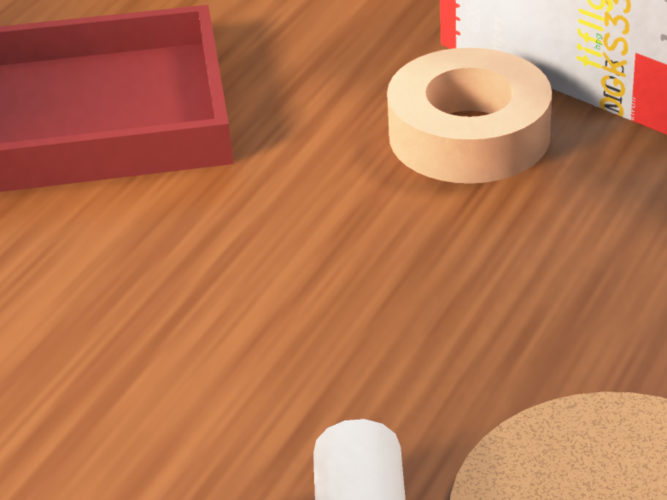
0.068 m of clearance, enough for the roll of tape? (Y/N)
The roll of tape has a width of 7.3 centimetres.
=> N.
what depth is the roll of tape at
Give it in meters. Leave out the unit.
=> 0.744
